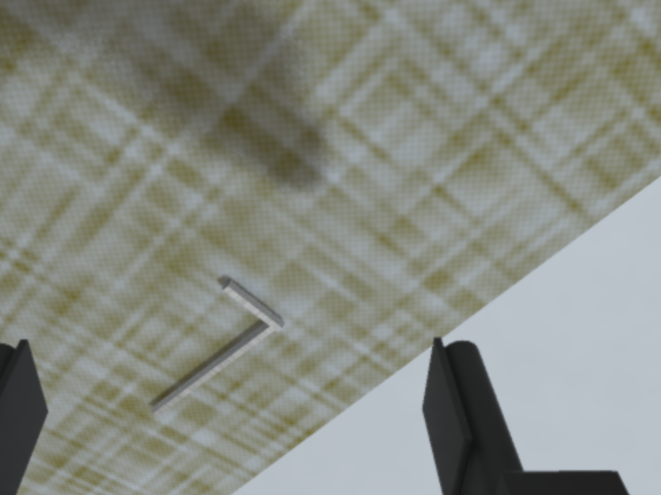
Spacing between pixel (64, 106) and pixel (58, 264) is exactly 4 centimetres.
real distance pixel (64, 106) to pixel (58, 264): 4 centimetres
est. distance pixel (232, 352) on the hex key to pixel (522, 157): 8.3 centimetres
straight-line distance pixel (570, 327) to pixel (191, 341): 9.6 centimetres
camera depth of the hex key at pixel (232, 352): 16.6 centimetres
